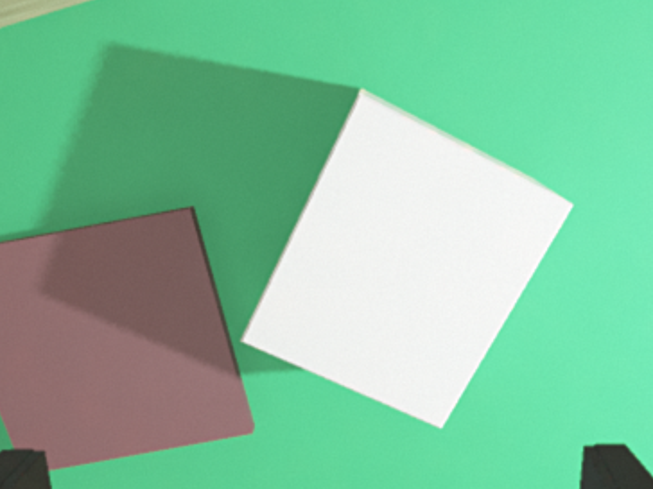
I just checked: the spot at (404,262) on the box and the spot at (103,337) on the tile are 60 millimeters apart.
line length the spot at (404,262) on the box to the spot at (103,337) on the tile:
60 millimeters
